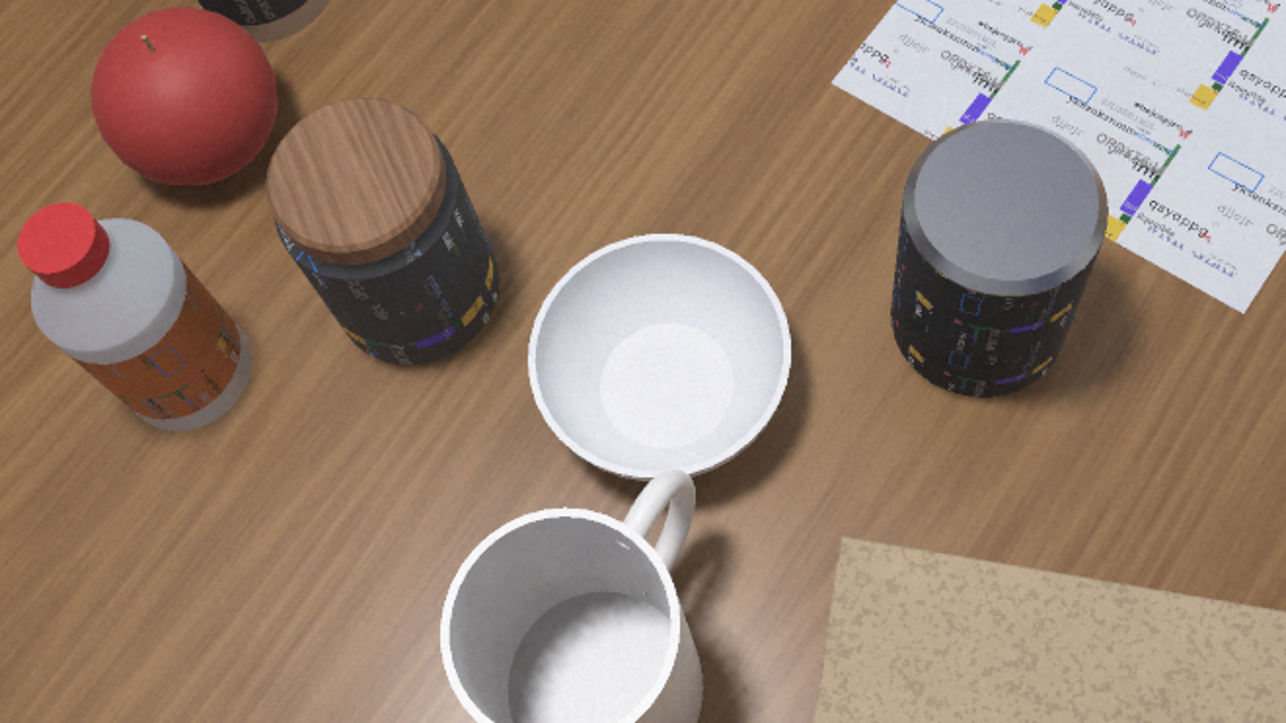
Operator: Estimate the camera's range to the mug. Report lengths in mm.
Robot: 596
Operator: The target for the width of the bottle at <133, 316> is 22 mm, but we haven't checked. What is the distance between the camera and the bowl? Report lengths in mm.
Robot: 647
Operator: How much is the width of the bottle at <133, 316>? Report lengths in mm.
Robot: 55
